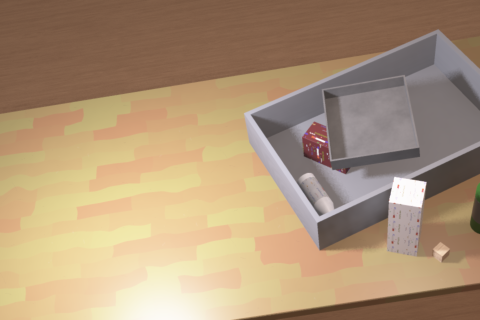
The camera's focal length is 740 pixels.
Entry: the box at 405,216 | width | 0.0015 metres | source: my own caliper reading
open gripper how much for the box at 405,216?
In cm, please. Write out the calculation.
0.0015 metres can't be right, so I'll go by the picture.
Distance ~ 163.4 cm
Edges: (388, 215), (422, 218)
Apparent size = sqrt((422 - 388)**2 + (218 - 215)**2) = 34 px
True size = distance * apparent size / focal length = 163.4 * 34 / 740 = 7.5 cm
